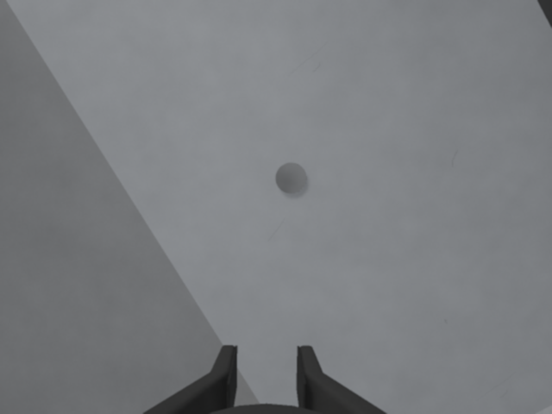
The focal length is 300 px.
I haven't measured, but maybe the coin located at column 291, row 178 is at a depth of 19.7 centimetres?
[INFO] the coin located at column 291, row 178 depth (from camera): 22.5 centimetres
